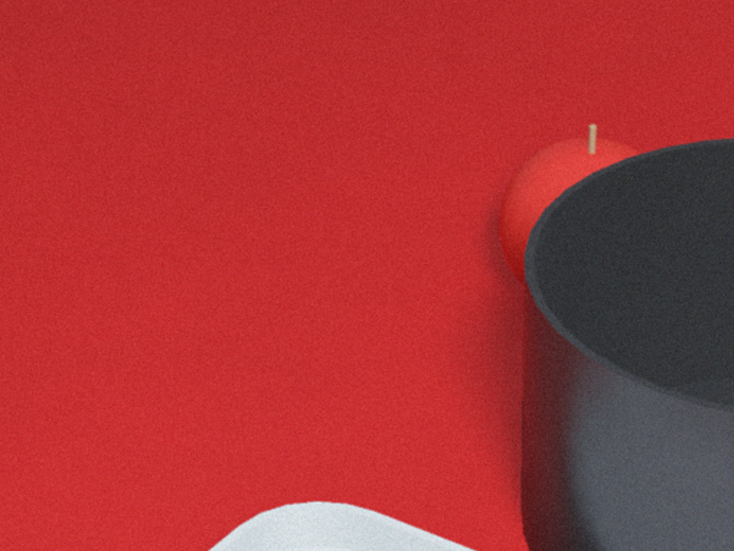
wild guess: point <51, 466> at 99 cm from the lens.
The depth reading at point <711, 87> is 137.2 cm.
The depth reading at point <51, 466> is 114 cm.
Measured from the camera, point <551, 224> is 109.8 cm away.
